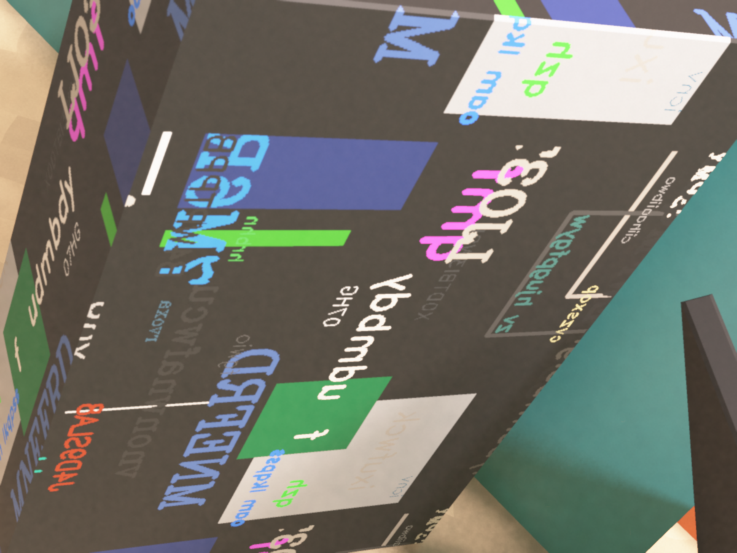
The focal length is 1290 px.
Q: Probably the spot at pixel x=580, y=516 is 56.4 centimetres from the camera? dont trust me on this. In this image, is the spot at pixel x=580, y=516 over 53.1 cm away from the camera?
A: No.
